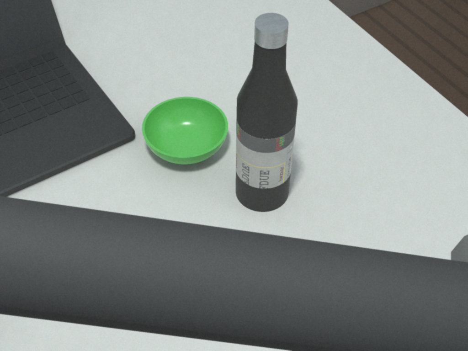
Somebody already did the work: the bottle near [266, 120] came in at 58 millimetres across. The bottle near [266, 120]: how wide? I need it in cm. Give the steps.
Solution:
True span ≈ 5.8 cm (given)
Answer: 5.8 cm
